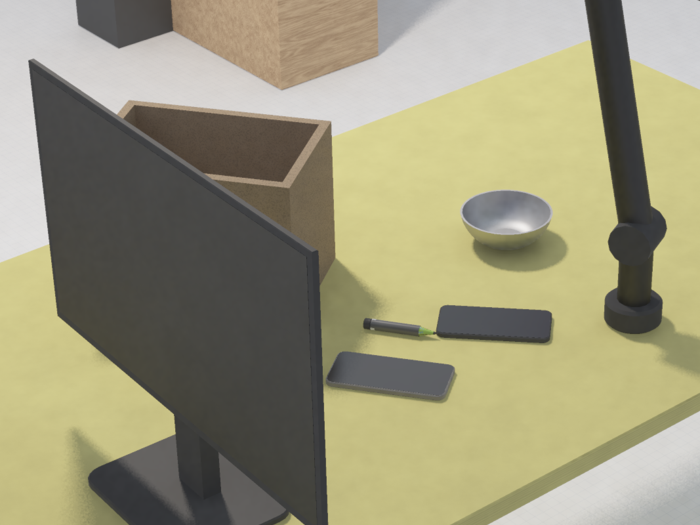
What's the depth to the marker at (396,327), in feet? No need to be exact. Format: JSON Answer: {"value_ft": 9}
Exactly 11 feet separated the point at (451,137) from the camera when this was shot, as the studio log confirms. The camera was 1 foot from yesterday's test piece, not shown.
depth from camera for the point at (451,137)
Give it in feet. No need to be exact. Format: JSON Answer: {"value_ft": 11}
